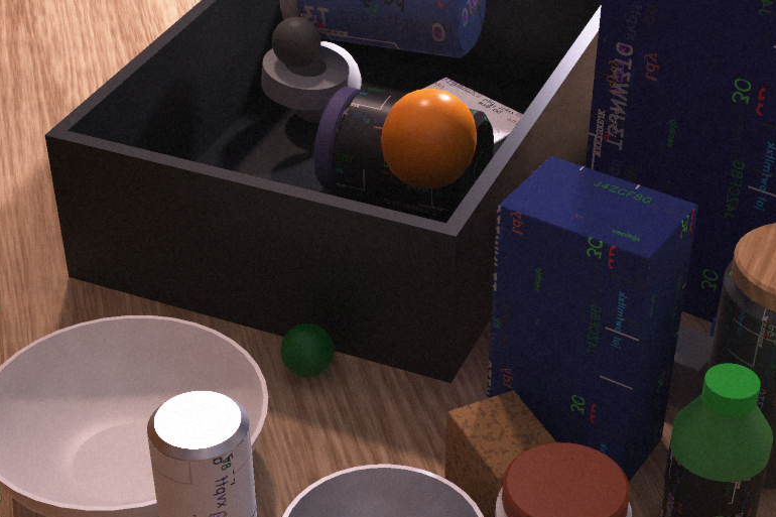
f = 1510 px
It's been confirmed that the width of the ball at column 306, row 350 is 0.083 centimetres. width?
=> About 3 centimetres, going by the photo. Is 0.083 centimetres a typo?
